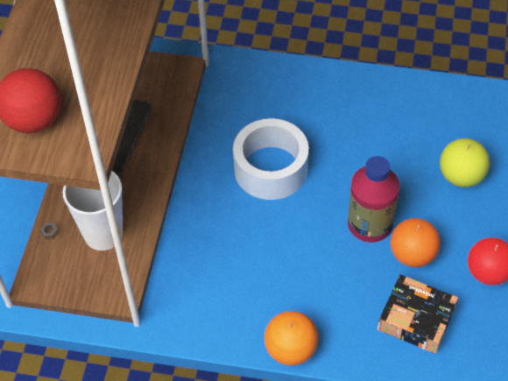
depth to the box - 129cm.
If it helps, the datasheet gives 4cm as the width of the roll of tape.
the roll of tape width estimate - 4cm.
